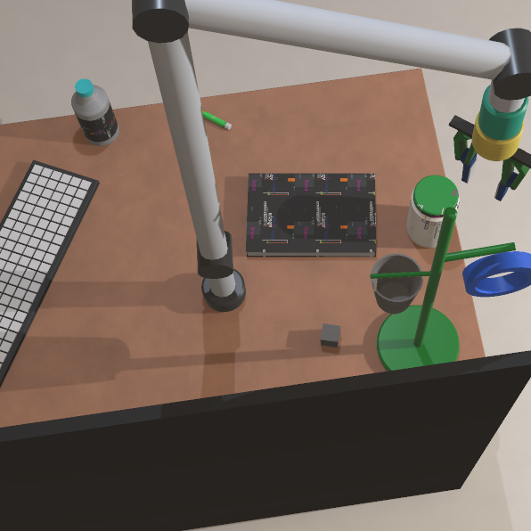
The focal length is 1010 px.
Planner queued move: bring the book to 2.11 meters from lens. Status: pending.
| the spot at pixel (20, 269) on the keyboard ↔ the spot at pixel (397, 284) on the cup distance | 0.67 meters |
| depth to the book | 1.78 meters |
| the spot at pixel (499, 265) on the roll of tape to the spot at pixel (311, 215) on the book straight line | 0.49 meters |
